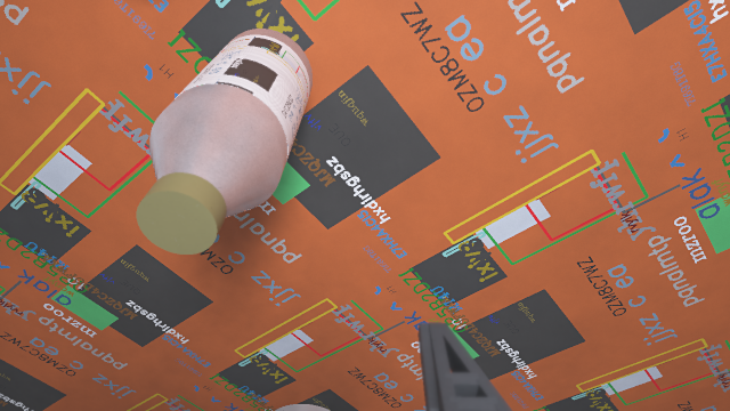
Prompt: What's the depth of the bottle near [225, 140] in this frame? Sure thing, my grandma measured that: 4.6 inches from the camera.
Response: 4.6 inches

